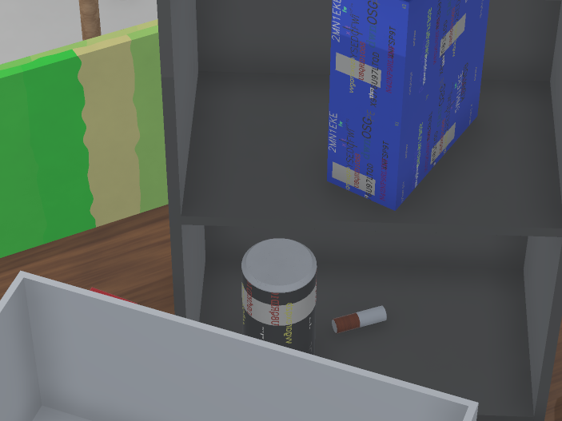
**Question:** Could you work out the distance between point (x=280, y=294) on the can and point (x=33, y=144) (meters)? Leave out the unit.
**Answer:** 0.39

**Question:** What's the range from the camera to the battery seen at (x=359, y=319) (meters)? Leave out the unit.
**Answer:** 1.67

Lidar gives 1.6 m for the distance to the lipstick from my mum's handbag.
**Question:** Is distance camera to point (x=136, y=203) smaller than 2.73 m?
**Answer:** yes

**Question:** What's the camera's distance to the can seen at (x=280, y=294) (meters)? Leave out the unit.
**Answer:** 1.55

